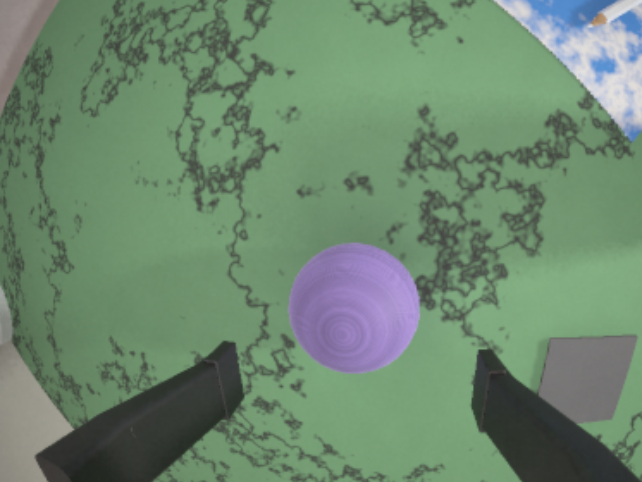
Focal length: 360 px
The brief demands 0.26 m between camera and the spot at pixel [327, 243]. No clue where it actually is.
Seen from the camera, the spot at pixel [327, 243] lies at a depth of 0.214 m.
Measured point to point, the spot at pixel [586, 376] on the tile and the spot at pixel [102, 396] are 0.421 m apart.
